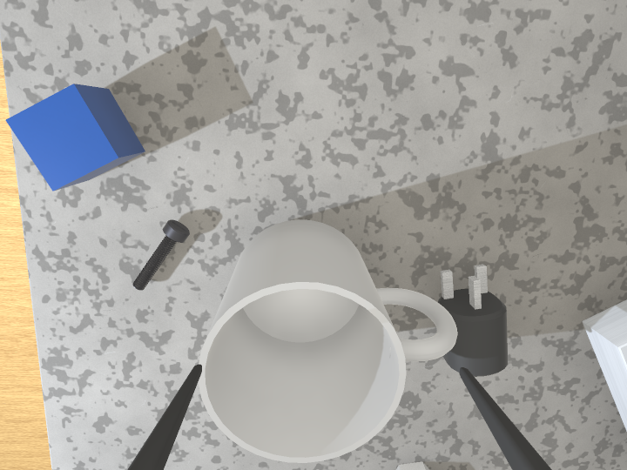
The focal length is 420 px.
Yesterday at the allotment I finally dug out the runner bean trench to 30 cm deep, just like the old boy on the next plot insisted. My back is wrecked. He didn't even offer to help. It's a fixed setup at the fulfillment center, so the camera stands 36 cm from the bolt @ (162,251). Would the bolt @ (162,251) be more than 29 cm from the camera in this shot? yes
